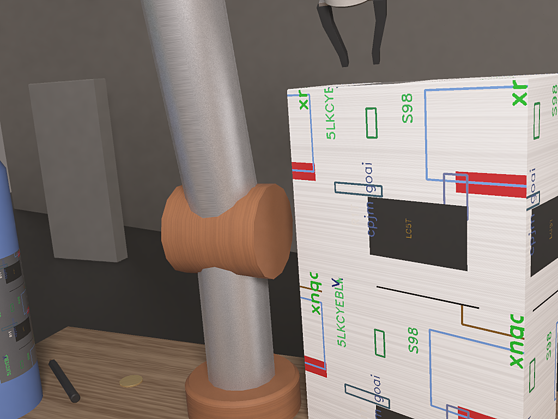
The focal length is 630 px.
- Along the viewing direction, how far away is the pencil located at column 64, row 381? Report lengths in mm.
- The pencil located at column 64, row 381 sits about 642 millimetres away.
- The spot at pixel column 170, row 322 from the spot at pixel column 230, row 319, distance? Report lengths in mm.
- Roughly 2060 millimetres.
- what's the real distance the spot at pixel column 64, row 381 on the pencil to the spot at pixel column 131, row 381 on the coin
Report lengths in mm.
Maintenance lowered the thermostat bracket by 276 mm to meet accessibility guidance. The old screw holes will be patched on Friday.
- Estimated: 67 millimetres.
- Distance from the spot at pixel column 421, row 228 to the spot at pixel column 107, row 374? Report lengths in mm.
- It's about 406 millimetres.
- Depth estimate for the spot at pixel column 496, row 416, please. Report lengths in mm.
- Around 419 millimetres.
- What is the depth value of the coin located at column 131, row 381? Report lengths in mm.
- 647 millimetres or so.
